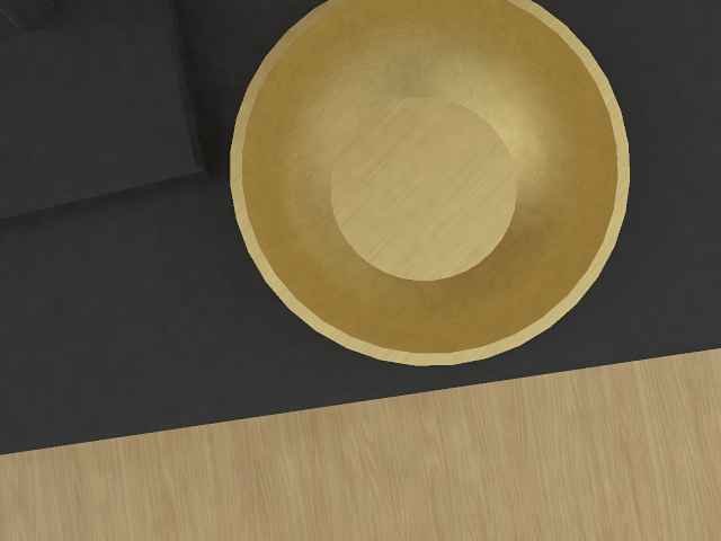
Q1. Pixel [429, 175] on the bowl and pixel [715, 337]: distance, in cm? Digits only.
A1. 9.3

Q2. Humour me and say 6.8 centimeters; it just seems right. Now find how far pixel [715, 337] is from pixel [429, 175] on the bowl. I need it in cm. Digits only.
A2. 9.3

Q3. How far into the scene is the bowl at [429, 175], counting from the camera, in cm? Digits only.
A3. 26.5

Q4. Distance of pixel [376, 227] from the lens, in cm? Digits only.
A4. 26.4

